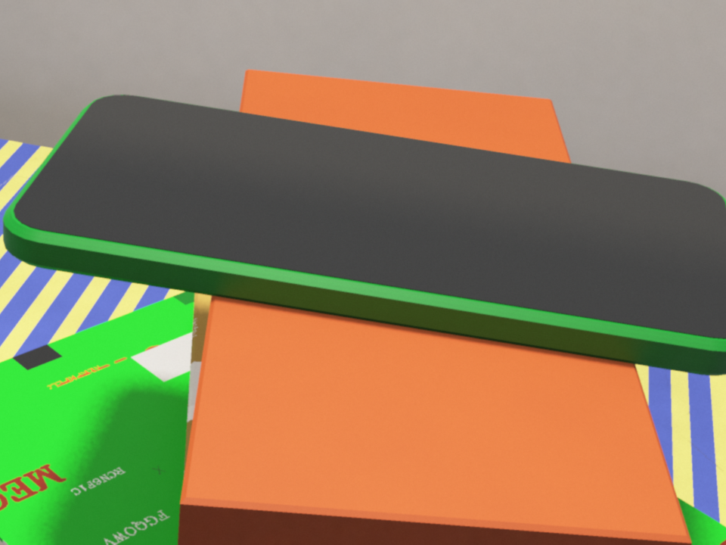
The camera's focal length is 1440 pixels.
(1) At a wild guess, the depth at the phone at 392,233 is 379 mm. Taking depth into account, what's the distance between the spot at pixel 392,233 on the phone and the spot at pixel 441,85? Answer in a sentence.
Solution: Between the spot at pixel 392,233 on the phone and the spot at pixel 441,85, the distance is 373 mm.
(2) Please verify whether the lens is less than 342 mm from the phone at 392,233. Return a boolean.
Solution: True
